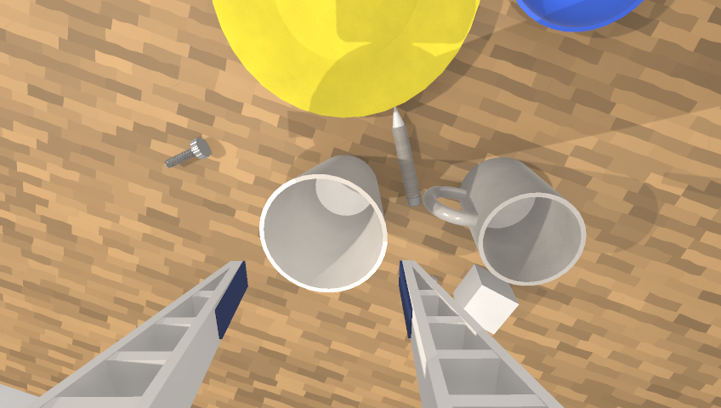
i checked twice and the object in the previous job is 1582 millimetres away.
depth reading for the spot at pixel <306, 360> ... 436 millimetres
